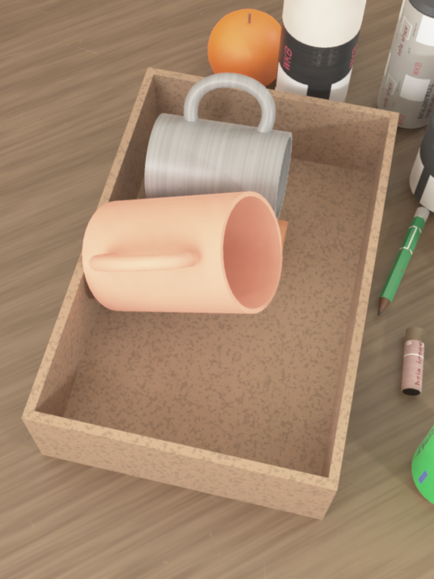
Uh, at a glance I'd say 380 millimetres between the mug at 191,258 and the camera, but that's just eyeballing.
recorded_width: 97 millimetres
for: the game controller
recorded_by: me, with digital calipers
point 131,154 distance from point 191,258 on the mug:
164 millimetres
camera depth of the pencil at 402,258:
660 millimetres
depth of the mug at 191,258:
514 millimetres
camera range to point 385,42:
782 millimetres
